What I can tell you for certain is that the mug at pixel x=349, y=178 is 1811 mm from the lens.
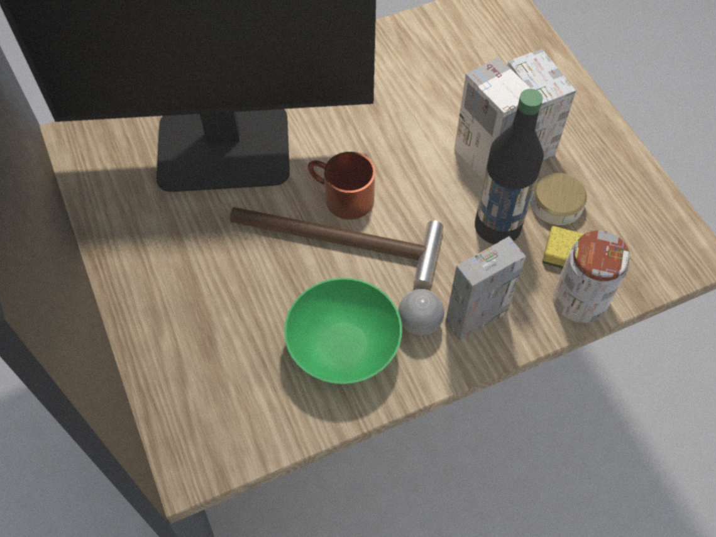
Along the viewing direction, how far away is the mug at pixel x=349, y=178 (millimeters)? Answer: 1811 mm.
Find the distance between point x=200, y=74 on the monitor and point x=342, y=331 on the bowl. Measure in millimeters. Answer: 576 mm.
